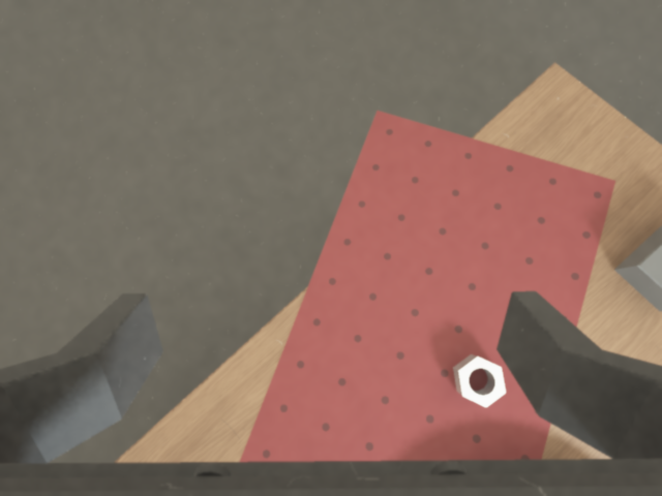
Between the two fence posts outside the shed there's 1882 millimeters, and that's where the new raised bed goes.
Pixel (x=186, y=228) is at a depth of 1243 millimeters.
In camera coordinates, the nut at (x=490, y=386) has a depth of 324 millimeters.
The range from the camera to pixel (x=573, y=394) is 81 millimeters.
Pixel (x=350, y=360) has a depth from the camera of 350 millimeters.
